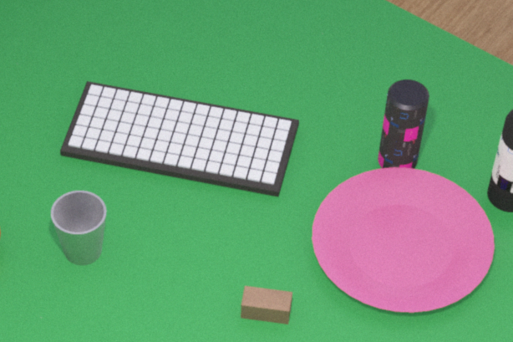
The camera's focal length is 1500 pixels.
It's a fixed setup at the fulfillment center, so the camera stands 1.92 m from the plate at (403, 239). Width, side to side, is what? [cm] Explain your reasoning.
Depth = 192.0 cm (given)
Opposite edges: (312, 239), (493, 239)
Apparent size = 493 − 312 = 181 px
True size = depth × apparent size ÷ focal length = 192.0 × 181 ÷ 1500 = 23.2 cm
